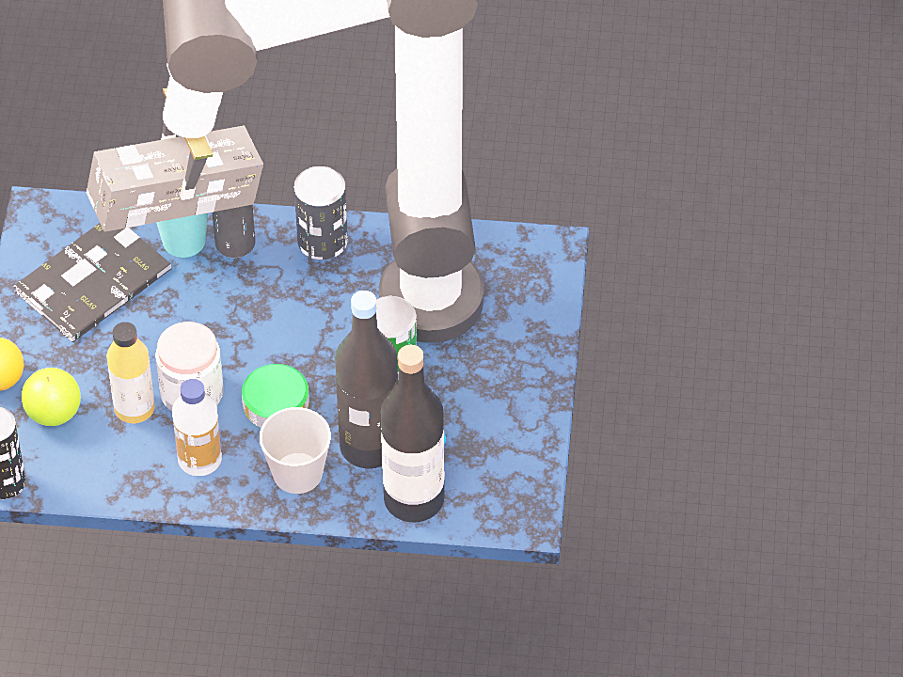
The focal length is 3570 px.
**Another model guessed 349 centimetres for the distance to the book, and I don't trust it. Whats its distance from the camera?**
465 centimetres or so.

